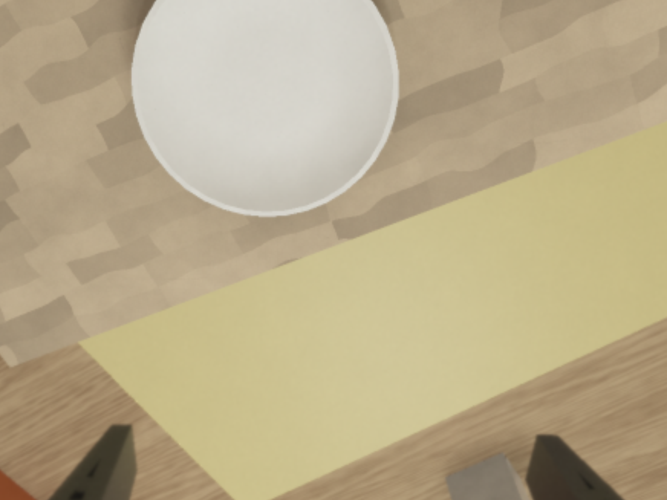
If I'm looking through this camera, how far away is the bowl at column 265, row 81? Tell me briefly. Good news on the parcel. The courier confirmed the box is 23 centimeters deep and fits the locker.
Approximately 33.7 centimeters.
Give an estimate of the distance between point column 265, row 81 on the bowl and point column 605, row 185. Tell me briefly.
That's roughly 21.2 centimeters.
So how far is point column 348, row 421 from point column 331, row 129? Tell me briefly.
roughly 22.5 centimeters
